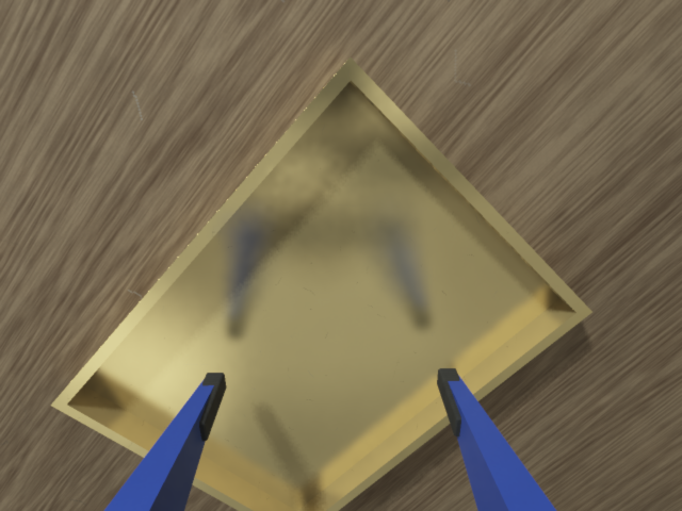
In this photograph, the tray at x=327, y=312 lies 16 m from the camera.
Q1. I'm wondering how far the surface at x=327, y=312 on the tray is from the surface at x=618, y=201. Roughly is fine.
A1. about 11 centimetres

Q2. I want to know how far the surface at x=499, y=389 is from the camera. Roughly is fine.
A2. about 18 centimetres

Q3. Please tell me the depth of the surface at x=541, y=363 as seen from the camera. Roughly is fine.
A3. about 17 centimetres

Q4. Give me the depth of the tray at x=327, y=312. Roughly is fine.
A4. Roughly 16 centimetres. The 16 m figure must have the wrong number or unit.

